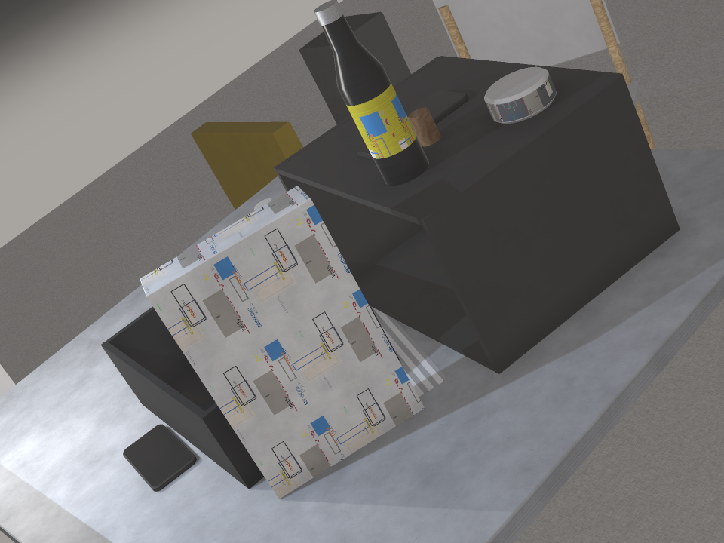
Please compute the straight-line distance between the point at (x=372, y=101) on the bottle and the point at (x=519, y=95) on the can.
Roughly 18.2 cm.
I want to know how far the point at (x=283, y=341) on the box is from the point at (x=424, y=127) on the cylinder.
Roughly 34.3 cm.
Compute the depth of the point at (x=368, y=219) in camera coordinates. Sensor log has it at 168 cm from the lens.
168 cm.
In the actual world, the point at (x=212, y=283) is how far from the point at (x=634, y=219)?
Roughly 54.3 cm.
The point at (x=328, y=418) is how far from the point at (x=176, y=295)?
Roughly 24.6 cm.
